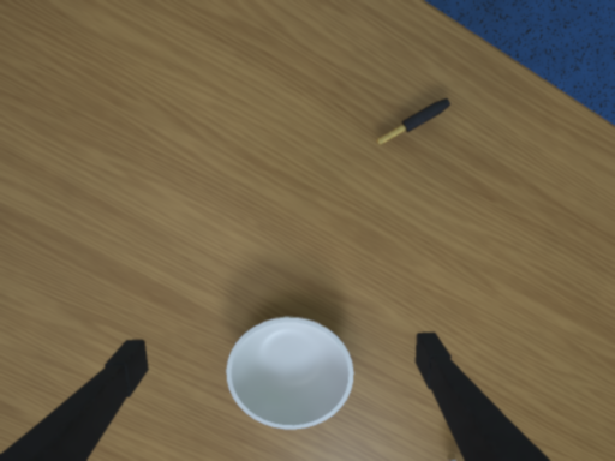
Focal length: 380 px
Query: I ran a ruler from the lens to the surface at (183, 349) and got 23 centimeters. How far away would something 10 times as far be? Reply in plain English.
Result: Going by the figure you gave, it's 230 centimeters.
